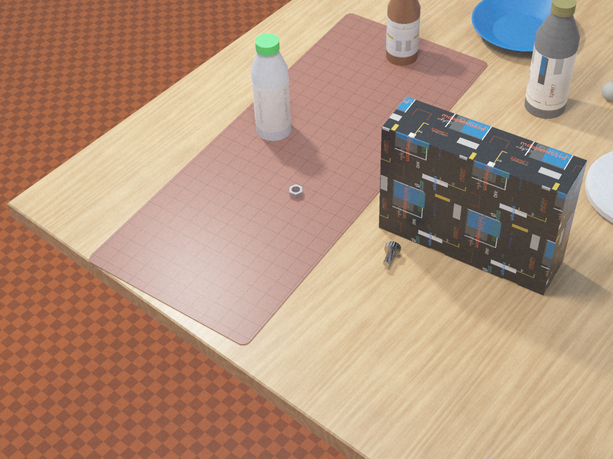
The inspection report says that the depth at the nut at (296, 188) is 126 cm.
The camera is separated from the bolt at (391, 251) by 117.3 cm.
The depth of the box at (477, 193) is 108.3 cm.
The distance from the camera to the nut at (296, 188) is 126 cm.
